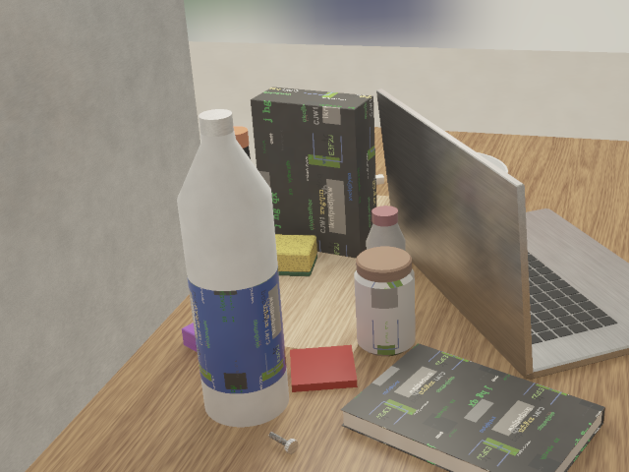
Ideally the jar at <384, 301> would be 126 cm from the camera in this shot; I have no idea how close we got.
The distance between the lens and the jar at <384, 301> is 97 cm.
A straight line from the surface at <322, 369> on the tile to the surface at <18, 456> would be 64 cm long.
